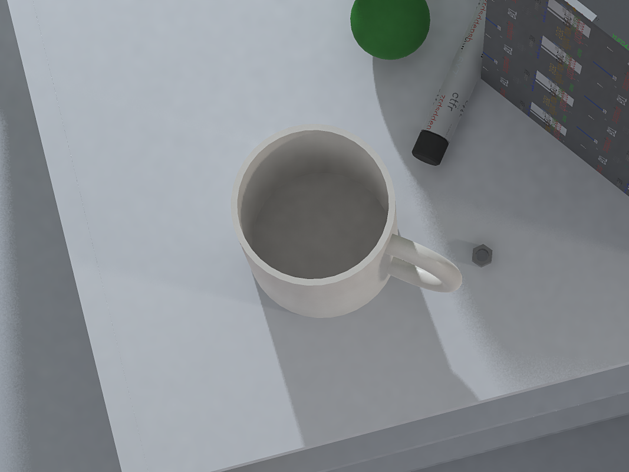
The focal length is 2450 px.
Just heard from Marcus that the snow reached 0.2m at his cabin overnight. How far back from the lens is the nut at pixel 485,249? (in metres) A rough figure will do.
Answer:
approximately 1.2m
